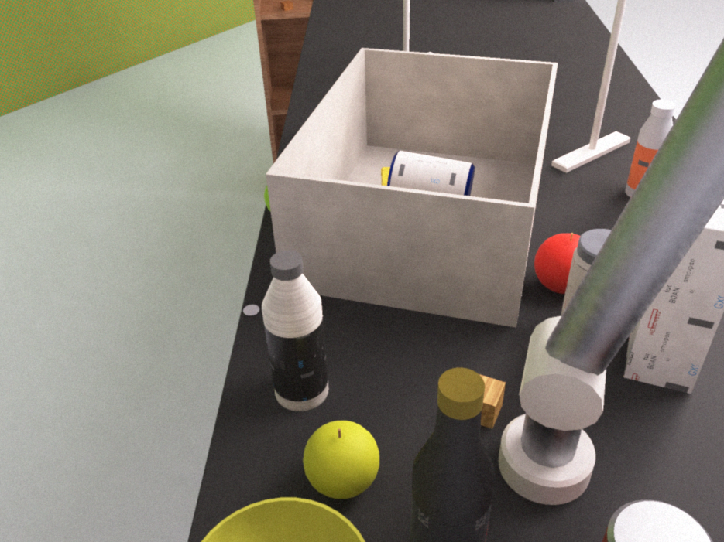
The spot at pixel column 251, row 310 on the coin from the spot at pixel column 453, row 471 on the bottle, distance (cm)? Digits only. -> 44
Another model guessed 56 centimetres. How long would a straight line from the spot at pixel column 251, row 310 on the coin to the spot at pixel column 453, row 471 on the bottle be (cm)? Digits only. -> 44
